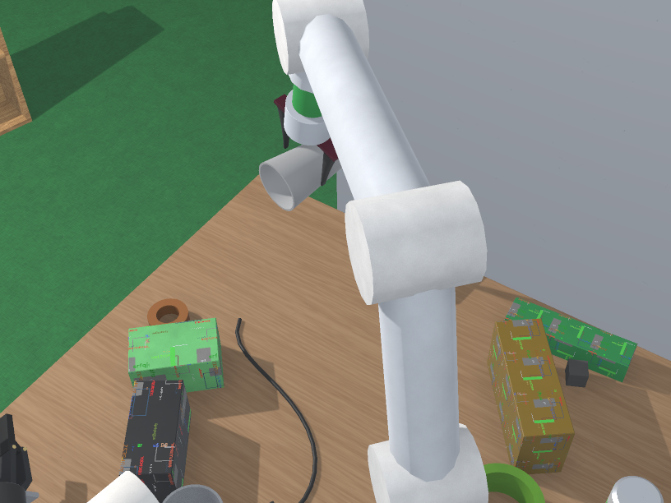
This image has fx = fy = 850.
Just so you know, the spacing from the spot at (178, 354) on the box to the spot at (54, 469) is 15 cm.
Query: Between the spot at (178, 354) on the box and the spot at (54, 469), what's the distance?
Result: 15 cm.
